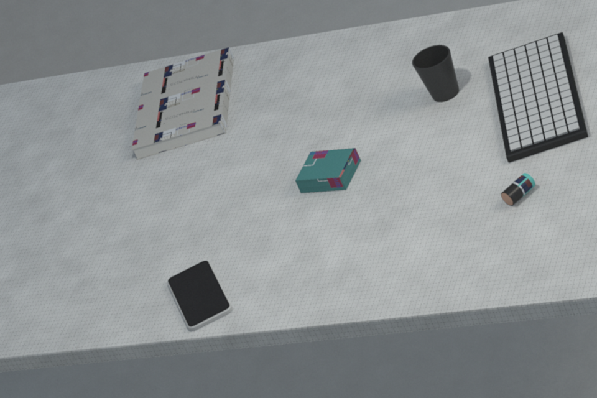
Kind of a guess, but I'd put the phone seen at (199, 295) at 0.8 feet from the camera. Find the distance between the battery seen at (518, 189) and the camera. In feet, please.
Approximately 11.3 feet.
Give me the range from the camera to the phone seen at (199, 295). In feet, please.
Around 11.6 feet.
